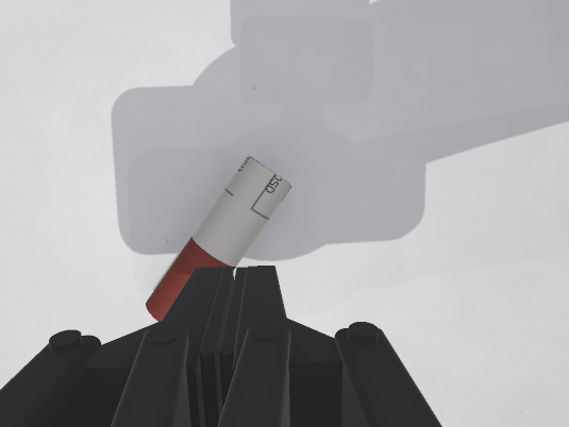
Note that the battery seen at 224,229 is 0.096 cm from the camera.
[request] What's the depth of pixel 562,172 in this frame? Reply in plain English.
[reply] The depth is 19.7 cm.
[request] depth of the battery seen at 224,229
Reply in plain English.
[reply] About 16.4 cm, going by the photo. Is 0.096 cm a typo?
